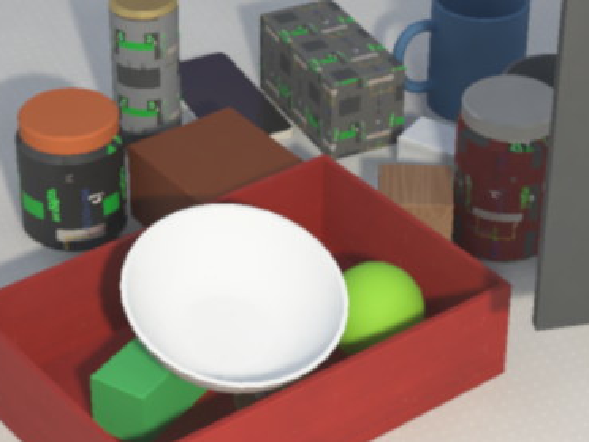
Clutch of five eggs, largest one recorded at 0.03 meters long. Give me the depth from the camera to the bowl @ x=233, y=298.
about 1.35 meters

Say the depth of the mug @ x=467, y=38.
about 1.6 meters

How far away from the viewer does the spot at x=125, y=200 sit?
about 1.5 meters

